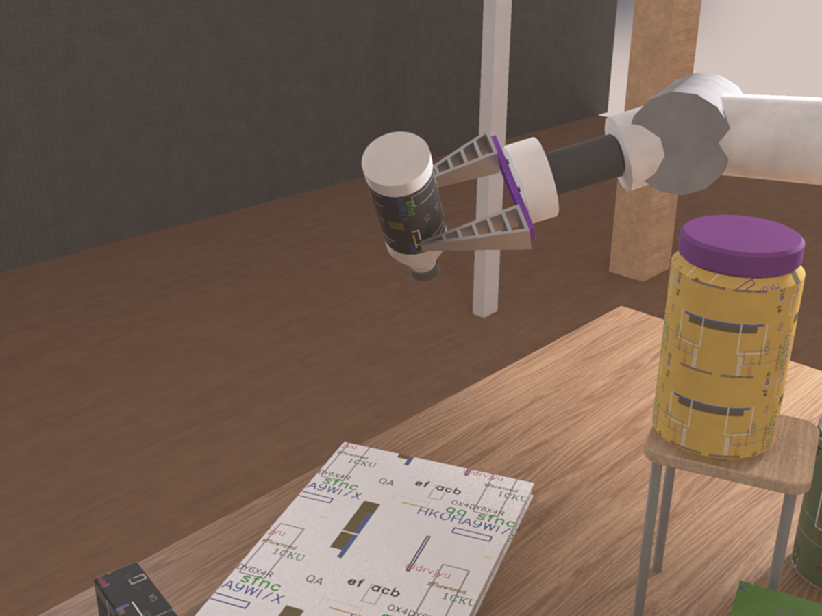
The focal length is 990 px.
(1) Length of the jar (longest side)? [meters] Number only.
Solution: 0.145
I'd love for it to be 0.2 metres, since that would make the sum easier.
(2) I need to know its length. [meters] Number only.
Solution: 0.145
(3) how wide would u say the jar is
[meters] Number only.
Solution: 0.072
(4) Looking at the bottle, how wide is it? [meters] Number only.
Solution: 0.057
